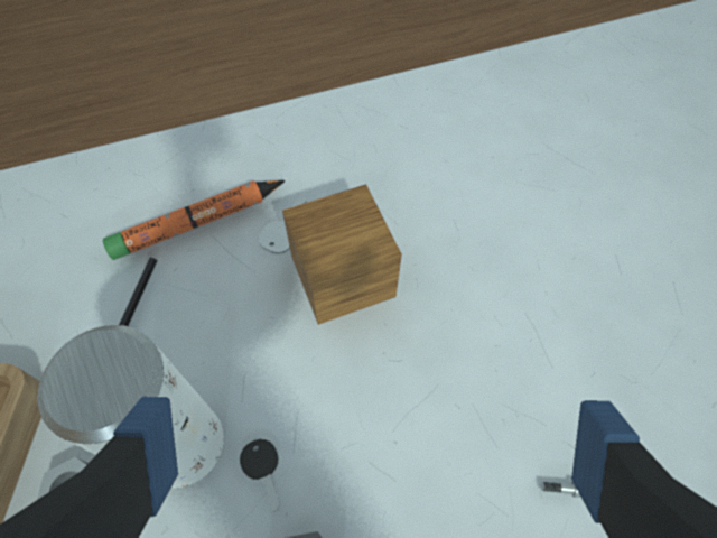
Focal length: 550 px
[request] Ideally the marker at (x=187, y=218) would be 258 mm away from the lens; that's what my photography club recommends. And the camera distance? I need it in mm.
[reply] 417 millimeters
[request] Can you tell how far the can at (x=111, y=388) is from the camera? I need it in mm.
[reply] 232 millimeters
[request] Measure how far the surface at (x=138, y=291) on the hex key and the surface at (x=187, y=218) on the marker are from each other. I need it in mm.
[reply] 66 millimeters
